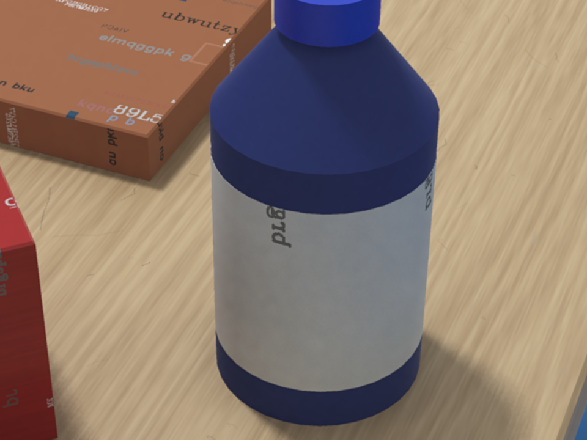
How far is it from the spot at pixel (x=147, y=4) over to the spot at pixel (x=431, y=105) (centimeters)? Roughly 23.5 centimetres
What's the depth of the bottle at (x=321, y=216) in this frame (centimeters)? Roughly 44 centimetres
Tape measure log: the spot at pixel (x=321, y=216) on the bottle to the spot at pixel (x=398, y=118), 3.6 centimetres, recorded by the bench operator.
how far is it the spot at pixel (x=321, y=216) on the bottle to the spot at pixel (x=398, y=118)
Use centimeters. 3.6 centimetres
